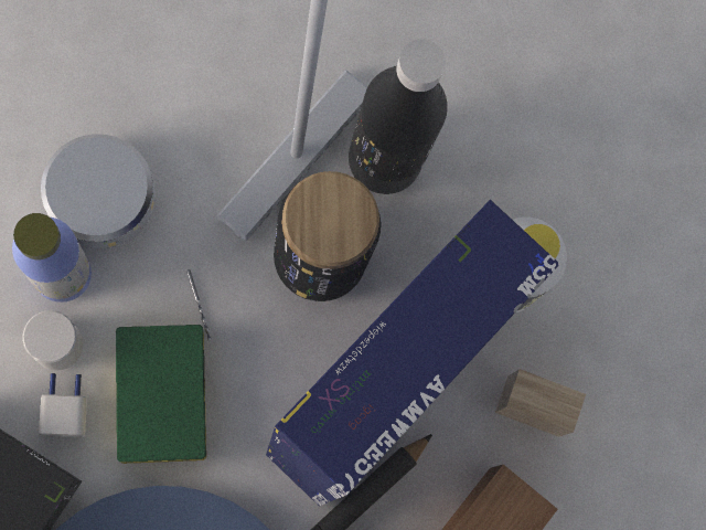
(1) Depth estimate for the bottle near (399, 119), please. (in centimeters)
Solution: The range from the camera to the bottle near (399, 119) is 94.8 cm.
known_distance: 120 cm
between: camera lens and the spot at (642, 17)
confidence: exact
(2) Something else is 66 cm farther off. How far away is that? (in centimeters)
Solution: That would be 186 cm.
